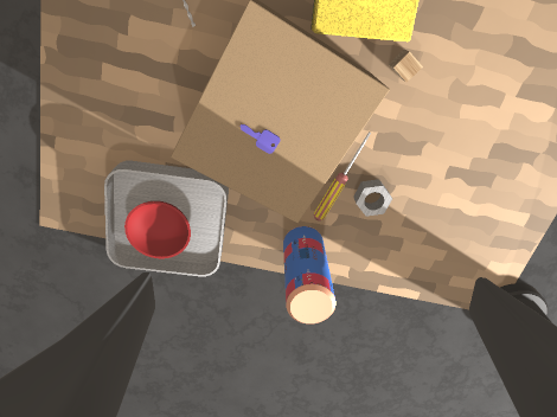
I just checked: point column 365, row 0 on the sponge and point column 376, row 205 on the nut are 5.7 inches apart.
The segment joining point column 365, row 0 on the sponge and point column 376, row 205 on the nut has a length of 5.7 inches.
